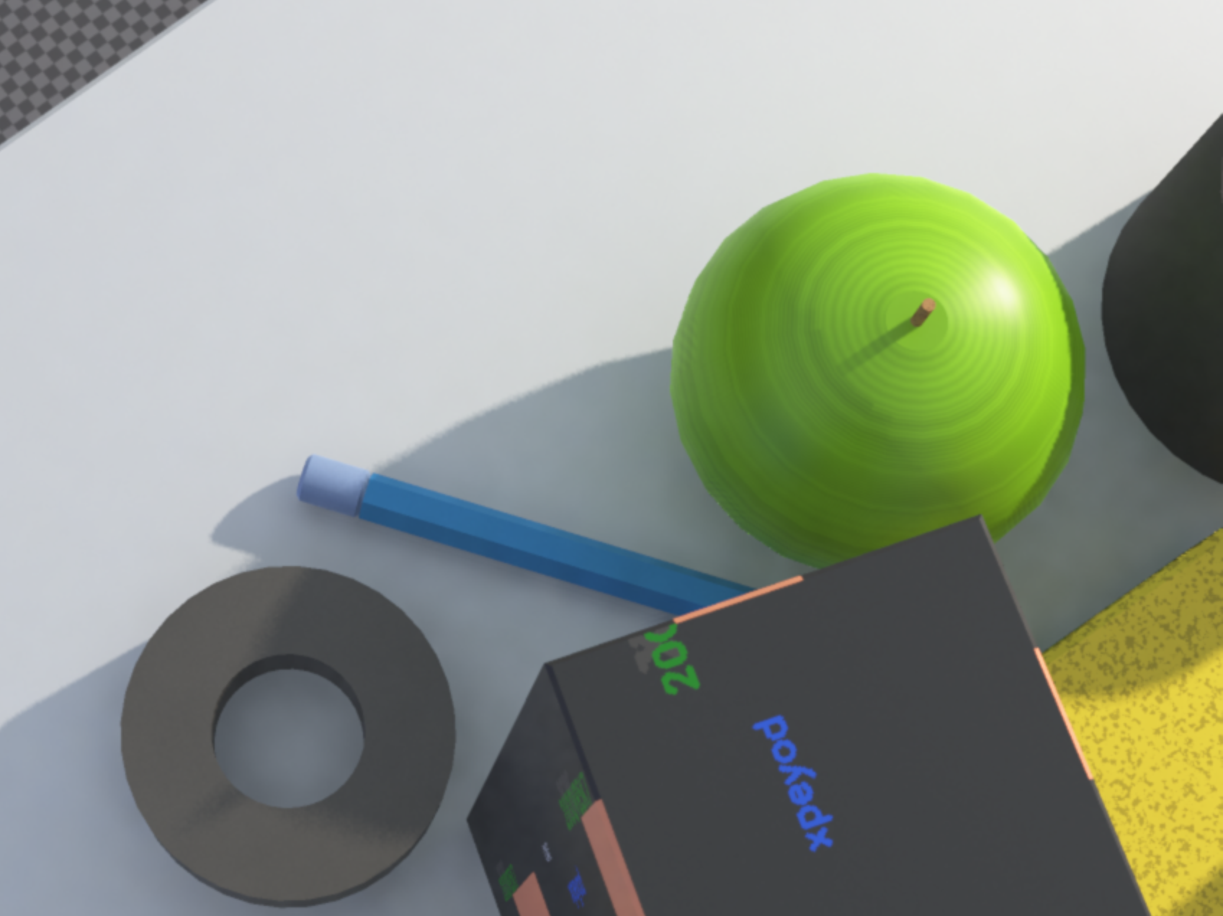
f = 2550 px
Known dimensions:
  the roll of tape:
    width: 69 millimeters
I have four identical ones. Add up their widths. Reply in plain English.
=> That comes to 276 millimeters.
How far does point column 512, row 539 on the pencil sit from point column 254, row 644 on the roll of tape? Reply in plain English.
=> From point column 254, row 644 on the roll of tape to point column 512, row 539 on the pencil it is 61 millimeters.
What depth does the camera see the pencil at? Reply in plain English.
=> The camera sees the pencil at a depth of 546 millimeters.
